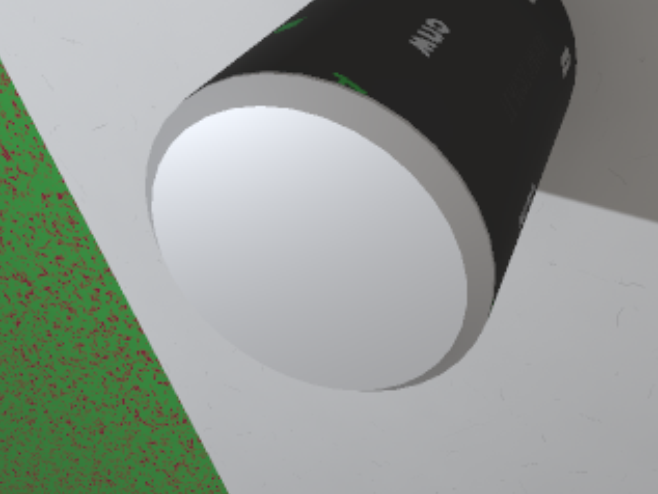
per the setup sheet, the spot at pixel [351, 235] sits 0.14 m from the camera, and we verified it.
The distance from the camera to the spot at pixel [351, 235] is 0.14 m.
